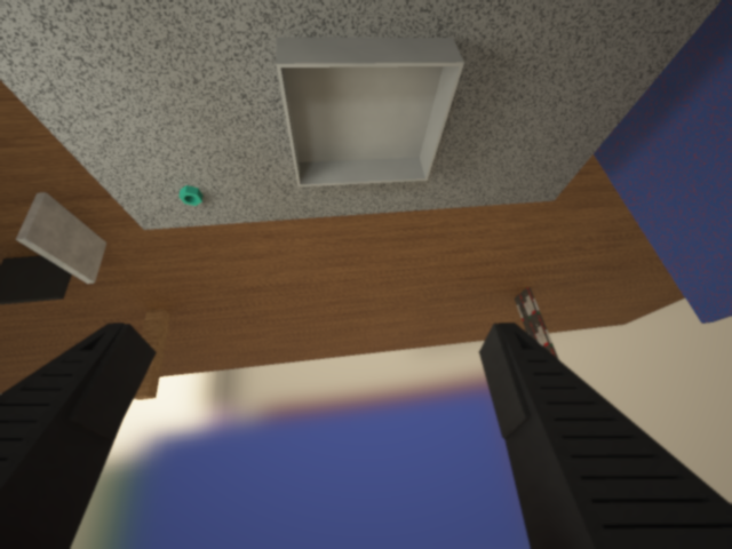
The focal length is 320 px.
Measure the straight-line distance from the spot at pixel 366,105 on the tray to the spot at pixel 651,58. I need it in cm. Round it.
33 centimeters
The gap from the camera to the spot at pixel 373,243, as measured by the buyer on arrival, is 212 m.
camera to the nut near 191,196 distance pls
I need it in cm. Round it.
47 centimeters
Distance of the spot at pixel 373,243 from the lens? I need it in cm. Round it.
212 m can't be right. It looks like about 212 centimeters.
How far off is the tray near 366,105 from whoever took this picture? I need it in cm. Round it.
38 centimeters
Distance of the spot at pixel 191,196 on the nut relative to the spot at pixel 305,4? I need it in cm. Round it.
30 centimeters
